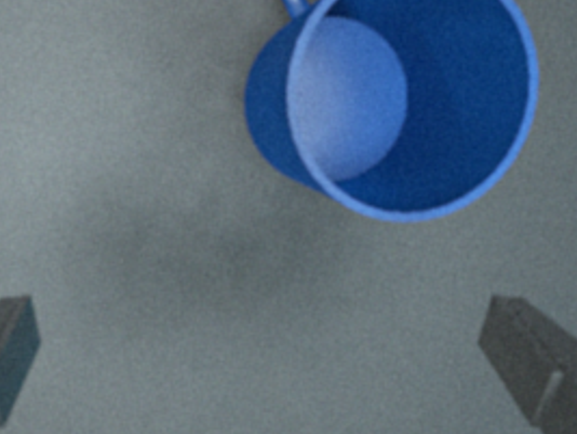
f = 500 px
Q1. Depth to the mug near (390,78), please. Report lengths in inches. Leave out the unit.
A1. 10.6

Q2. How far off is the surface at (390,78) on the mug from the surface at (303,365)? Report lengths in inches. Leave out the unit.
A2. 6.6

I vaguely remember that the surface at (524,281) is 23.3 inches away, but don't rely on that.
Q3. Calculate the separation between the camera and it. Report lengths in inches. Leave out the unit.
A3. 12.6

